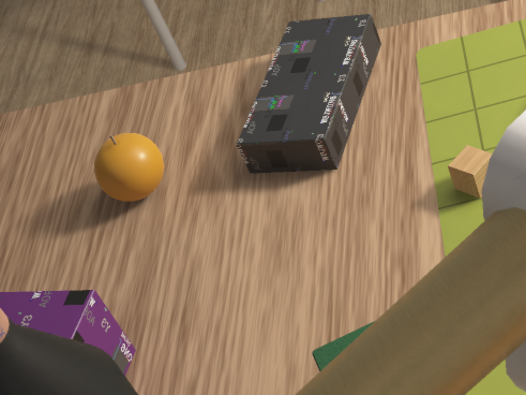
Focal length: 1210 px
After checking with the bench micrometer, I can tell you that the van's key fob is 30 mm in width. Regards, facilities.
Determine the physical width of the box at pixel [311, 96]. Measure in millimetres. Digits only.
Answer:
91
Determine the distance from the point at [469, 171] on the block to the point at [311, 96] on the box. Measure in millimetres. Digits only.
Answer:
184
